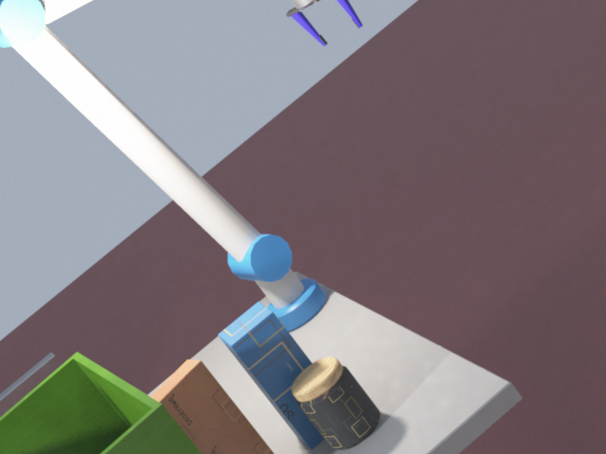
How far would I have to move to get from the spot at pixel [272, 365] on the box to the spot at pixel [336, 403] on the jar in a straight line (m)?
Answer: Roughly 0.11 m.
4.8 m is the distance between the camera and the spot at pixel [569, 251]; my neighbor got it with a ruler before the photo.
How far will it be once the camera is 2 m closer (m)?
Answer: 2.8 m.
